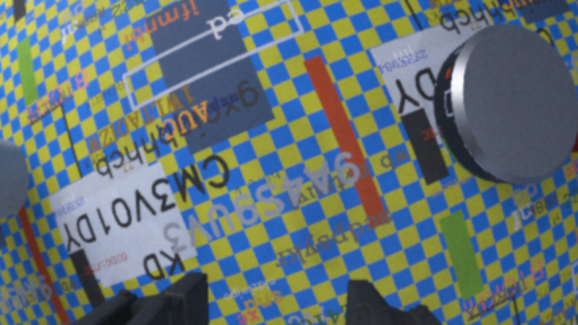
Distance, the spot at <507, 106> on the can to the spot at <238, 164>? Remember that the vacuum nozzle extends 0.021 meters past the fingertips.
approx. 0.143 meters
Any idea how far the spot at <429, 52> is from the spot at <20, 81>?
approx. 0.279 meters
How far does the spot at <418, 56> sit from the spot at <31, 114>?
approx. 0.258 meters
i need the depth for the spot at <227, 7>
approx. 0.188 meters
